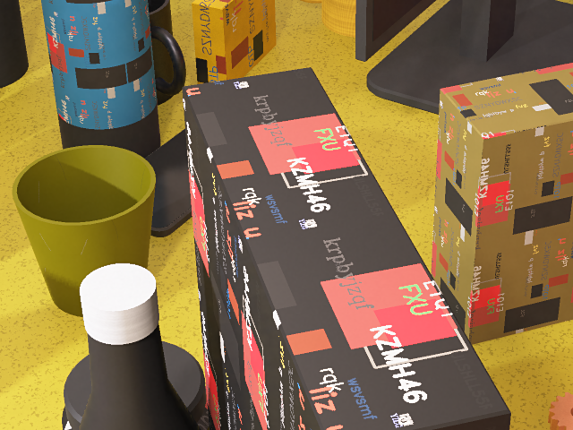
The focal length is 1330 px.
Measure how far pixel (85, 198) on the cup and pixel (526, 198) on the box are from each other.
Roughly 29.9 cm.
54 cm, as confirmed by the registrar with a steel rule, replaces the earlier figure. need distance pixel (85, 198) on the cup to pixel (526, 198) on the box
I get 54 cm.
